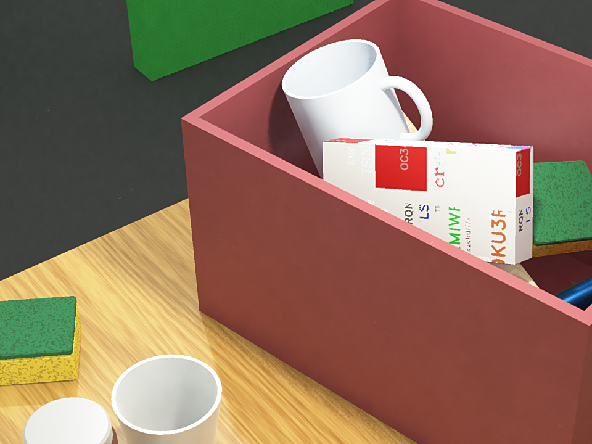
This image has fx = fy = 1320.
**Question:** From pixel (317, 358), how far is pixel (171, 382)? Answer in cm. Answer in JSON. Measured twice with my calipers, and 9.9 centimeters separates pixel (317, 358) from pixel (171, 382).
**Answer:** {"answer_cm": 9.9}

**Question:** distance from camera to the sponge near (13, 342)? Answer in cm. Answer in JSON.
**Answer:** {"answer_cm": 84.2}

